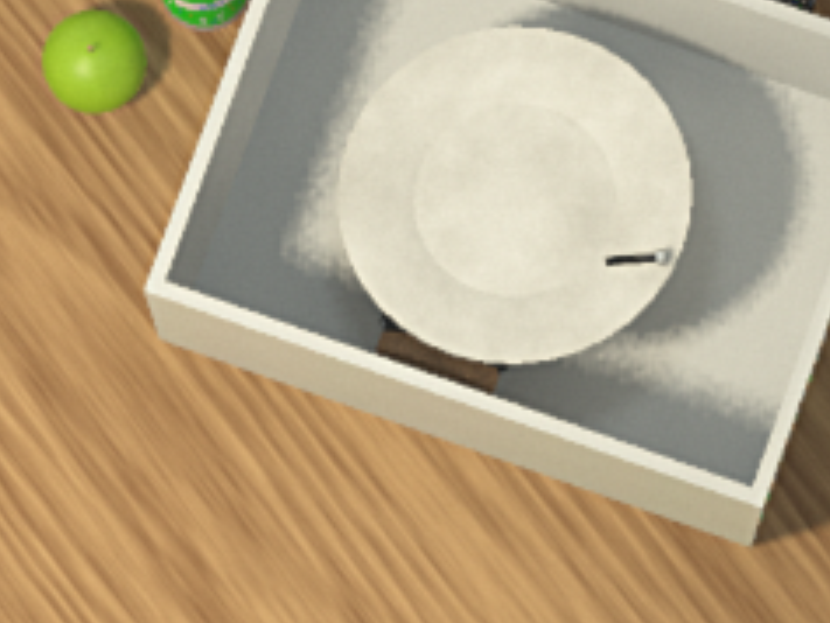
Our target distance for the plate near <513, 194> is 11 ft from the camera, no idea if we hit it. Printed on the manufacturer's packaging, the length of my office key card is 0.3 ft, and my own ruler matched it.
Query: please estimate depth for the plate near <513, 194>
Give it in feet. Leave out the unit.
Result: 12.4
